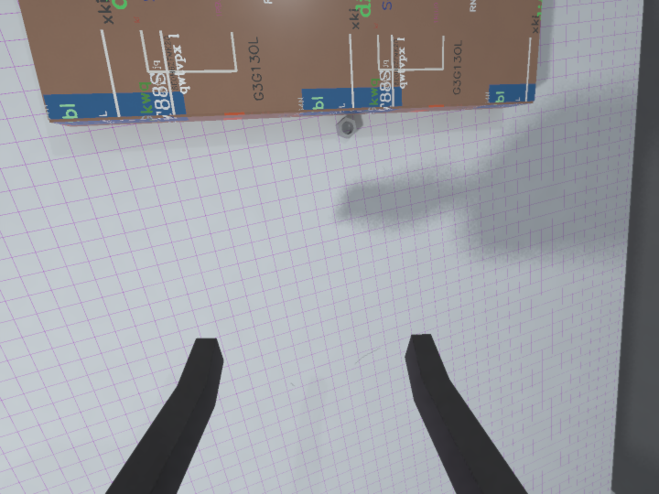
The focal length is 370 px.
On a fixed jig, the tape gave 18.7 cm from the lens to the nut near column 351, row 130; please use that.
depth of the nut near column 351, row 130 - 18.7 cm.
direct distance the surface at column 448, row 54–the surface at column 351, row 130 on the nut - 5.5 cm.
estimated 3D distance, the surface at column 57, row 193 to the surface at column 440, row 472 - 29.2 cm.
